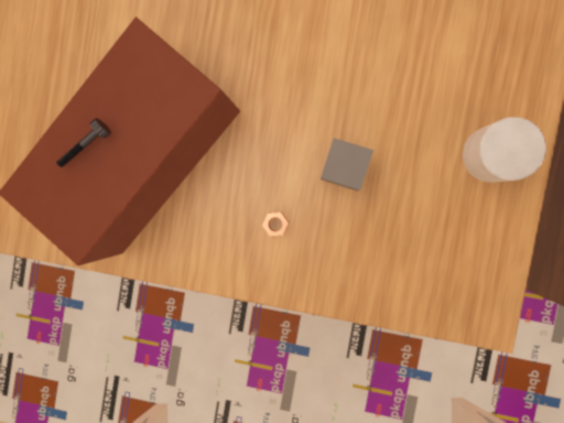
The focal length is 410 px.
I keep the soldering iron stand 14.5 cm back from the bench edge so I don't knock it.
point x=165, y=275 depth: 36.8 cm
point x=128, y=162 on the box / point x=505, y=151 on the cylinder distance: 27.6 cm
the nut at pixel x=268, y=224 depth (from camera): 34.9 cm
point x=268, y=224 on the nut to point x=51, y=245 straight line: 20.6 cm
